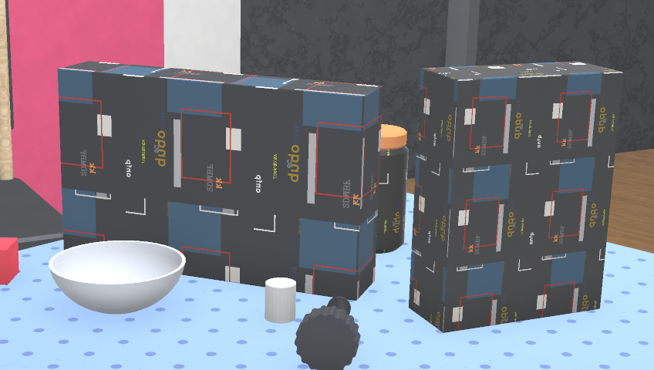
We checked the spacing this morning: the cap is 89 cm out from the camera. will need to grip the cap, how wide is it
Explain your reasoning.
Depth ≈ 89.0 cm (given)
Edge pixels: (264, 300), (295, 300)
Size in the image = 295 - 264 = 31 px
Focal length ≈ 1110 px
Real size = depth * size in the image / focal length = 89.0 * 31 / 1110 = 2.5 cm
